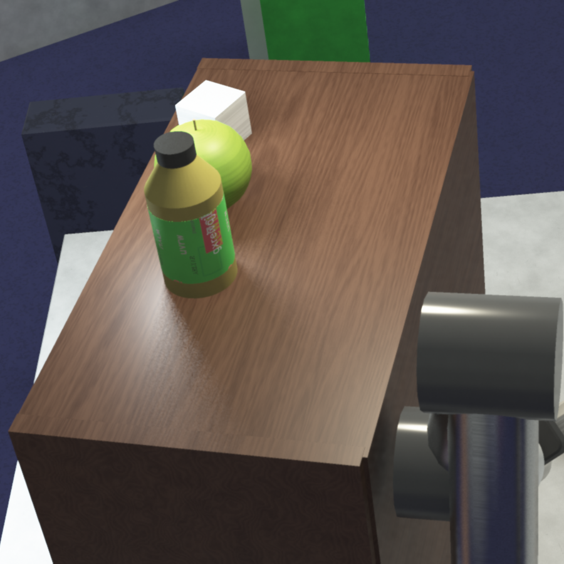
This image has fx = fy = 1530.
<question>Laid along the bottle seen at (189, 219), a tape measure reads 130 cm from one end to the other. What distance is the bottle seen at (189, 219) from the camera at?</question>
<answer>About 1133 millimetres</answer>
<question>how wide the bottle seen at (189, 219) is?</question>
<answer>About 57 millimetres</answer>
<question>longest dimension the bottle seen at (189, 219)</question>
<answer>130 cm can't be right. It looks like about 134 millimetres.</answer>
